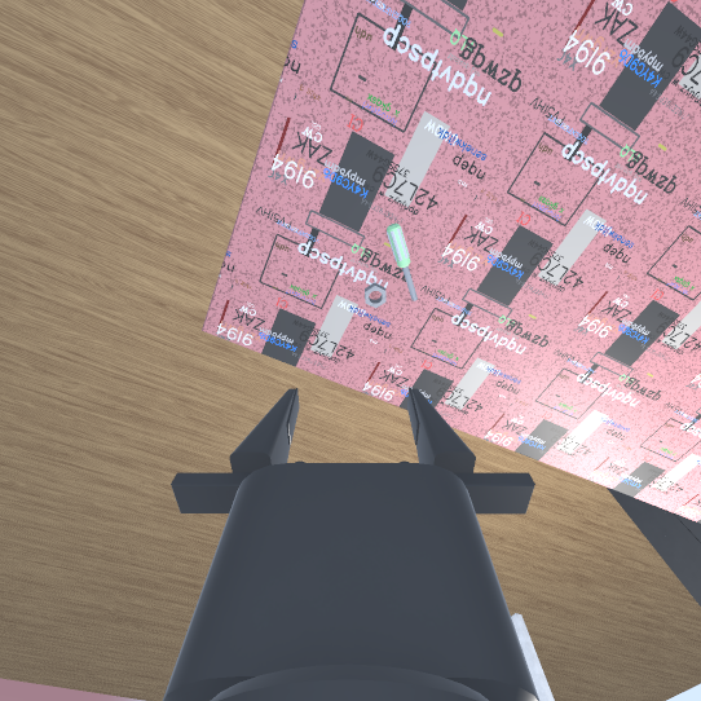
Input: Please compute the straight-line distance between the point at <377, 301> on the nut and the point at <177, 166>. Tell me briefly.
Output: approx 110.1cm
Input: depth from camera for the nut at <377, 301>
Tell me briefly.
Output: The nut at <377, 301> sits about 44.8cm away.
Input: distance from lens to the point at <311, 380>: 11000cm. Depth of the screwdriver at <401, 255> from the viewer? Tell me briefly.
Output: 41.3cm or so.
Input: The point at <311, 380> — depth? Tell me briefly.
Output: I think there's been a mix-up: it looks like 159.4cm, not 11000cm.
